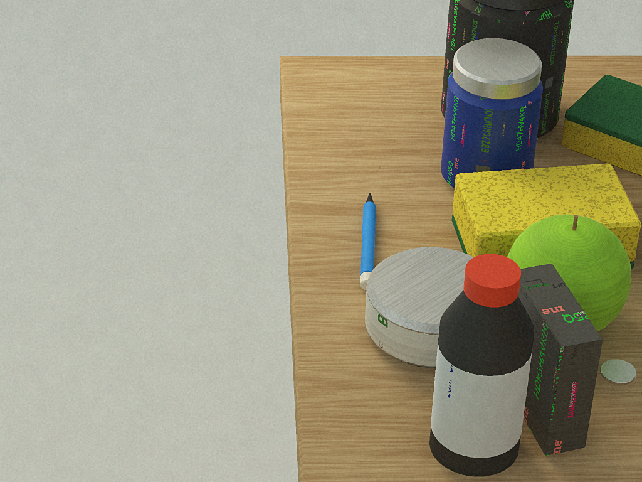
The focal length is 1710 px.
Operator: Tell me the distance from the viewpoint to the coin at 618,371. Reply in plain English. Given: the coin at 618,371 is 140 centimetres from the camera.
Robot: I'll go with the given 140 centimetres.
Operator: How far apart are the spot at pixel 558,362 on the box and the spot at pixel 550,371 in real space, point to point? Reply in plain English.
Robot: I get 2.2 centimetres.
